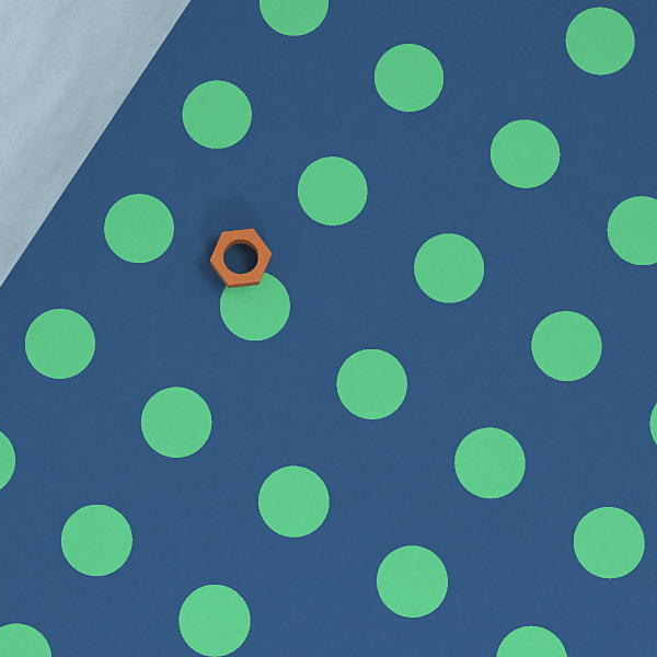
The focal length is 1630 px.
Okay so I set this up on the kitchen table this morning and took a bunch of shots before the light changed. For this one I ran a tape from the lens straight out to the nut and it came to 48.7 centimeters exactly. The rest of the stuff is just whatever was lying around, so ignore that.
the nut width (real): 1.6 centimeters
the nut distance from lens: 48.7 centimeters
